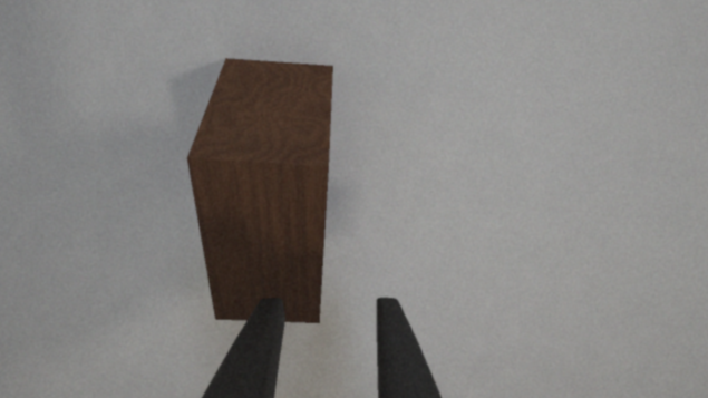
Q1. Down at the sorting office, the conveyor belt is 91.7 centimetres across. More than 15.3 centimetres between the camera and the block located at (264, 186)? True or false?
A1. false

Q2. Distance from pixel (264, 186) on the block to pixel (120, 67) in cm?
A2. 7.6

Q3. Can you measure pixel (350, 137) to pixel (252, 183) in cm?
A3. 6.4

